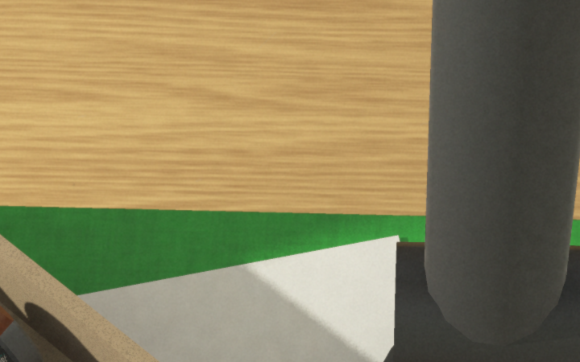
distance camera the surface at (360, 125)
182.8 centimetres

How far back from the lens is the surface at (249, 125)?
183.4 centimetres

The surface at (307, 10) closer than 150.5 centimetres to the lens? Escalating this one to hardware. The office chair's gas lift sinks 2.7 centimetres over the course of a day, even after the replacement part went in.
No

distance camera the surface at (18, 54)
190 centimetres

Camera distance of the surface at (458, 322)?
82.6 centimetres

